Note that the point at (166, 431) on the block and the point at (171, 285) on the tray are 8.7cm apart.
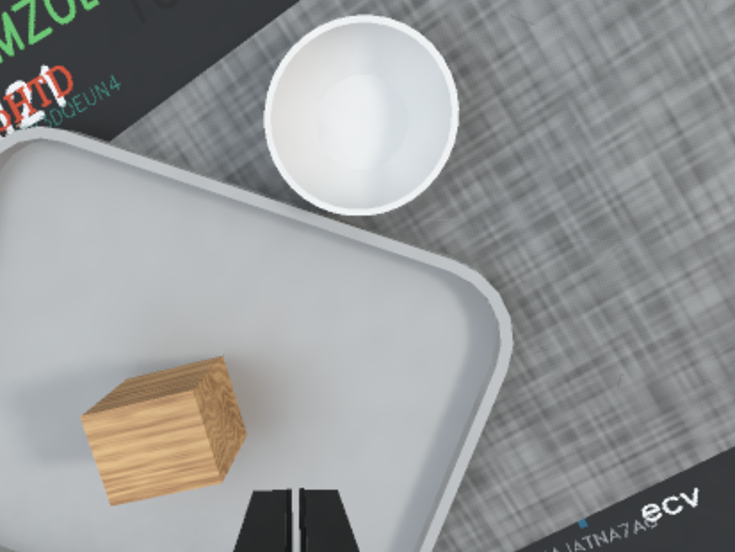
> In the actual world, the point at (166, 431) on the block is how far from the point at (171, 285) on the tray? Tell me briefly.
Straight line: 8.7cm.
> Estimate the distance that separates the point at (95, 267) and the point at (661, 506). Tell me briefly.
It comes to 33.4cm.
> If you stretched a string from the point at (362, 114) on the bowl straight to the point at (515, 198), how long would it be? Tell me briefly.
I get 8.8cm.
